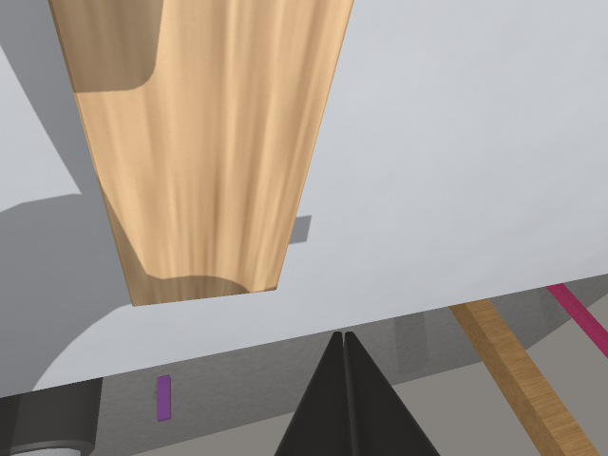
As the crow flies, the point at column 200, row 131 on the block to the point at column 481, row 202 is 0.203m.
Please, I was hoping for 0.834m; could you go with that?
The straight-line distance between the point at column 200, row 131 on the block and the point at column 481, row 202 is 0.203m.
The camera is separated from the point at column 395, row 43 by 0.126m.
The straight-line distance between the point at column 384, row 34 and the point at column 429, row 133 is 0.058m.
